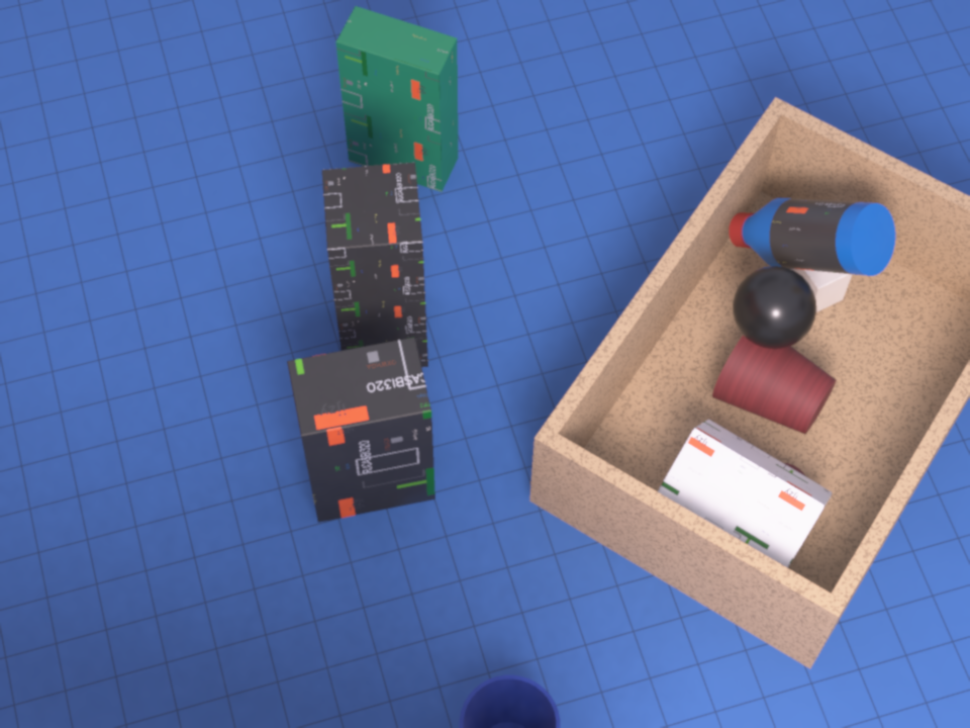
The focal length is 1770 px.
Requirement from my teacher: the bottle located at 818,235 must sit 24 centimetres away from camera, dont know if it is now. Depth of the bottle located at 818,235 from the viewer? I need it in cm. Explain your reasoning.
Actual span ≈ 5.8 cm
Edges: (809, 270), (815, 199)
Span in pixels = sqrt((815 - 809)^2 + (270 - 199)^2) = 71 px
Distance = focal length * actual span / span in pixels = 1770 * 5.8 / 71 = 144.6 cm
